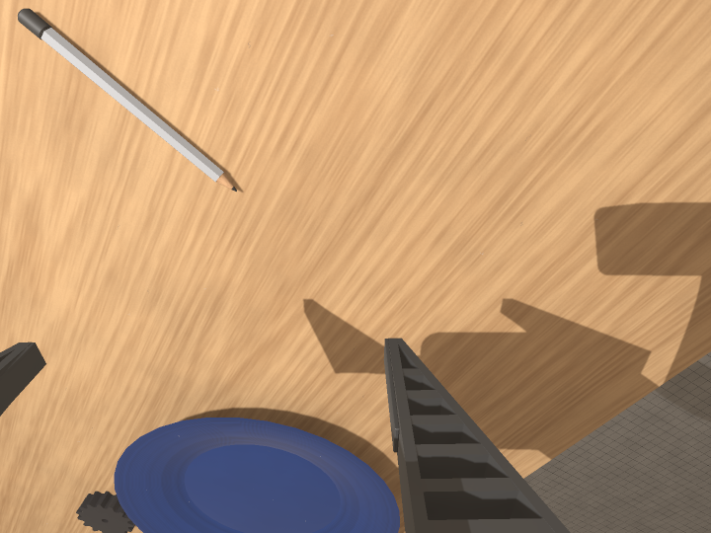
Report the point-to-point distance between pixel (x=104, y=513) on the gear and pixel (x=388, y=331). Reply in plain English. The vector from pixel (x=104, y=513) on the gear to pixel (x=388, y=331) has a length of 325 mm.
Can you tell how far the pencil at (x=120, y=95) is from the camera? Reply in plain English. Along the camera's viewing axis, the pencil at (x=120, y=95) is 185 mm out.
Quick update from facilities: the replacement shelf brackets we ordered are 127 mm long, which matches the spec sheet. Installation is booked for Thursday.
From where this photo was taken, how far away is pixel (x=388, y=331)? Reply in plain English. Seen from the camera, pixel (x=388, y=331) lies at a depth of 251 mm.
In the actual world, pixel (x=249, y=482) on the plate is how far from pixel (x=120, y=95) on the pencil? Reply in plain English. In the real scene, pixel (x=249, y=482) on the plate and pixel (x=120, y=95) on the pencil are separated by 300 mm, point to point.
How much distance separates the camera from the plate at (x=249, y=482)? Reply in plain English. The plate at (x=249, y=482) is at a depth of 335 mm.
